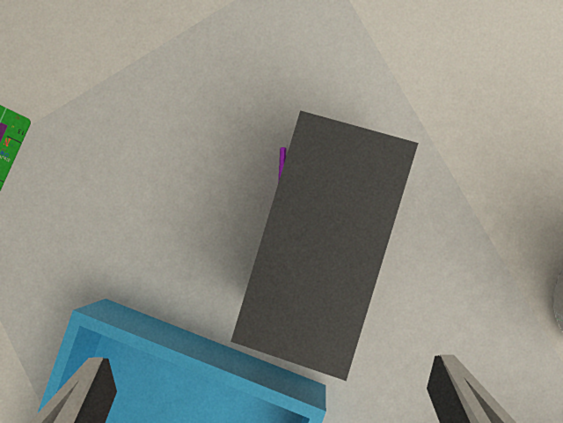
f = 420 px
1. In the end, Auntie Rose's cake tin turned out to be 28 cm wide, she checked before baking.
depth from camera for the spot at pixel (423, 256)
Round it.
25 cm.
